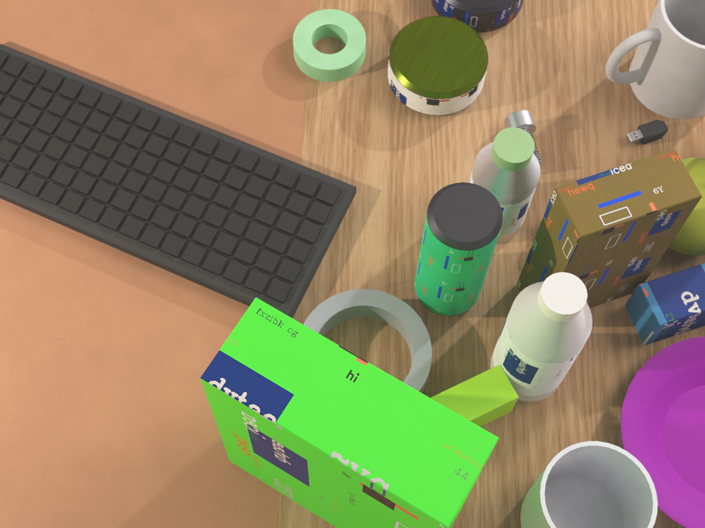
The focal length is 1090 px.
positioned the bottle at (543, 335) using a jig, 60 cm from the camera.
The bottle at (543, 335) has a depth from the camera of 60 cm.
